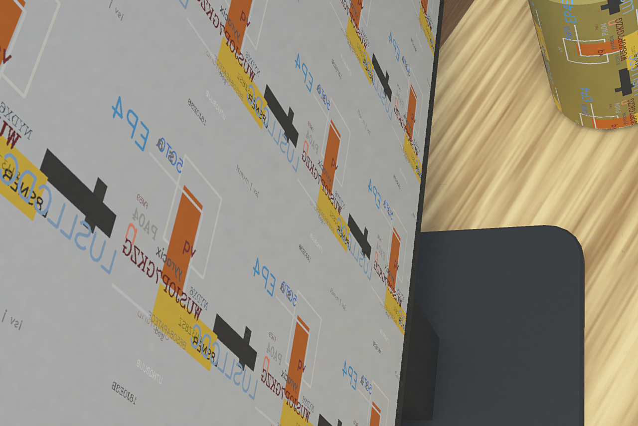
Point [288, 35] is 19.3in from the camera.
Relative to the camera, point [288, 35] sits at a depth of 19.3in.
